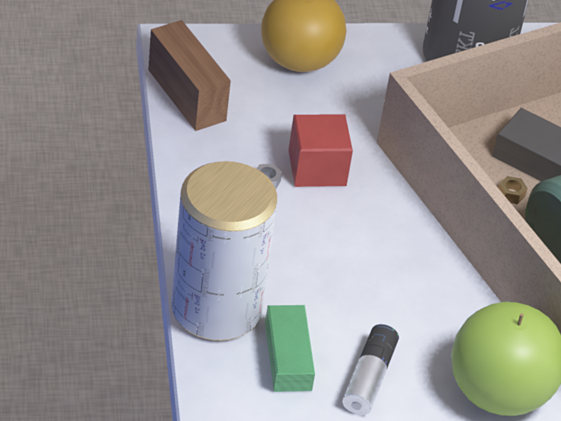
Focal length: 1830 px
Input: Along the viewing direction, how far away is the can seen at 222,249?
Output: About 1.23 m.
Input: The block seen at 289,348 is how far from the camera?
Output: That's 1.28 m.
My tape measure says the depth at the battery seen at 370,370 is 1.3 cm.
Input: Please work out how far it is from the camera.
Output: About 1.27 m, going by the photo. Is 1.3 cm a typo?
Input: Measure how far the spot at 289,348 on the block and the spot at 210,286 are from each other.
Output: Around 0.07 m.
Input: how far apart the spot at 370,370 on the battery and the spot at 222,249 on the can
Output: The distance is about 0.14 m.
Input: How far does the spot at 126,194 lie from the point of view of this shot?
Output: Approximately 2.54 m.
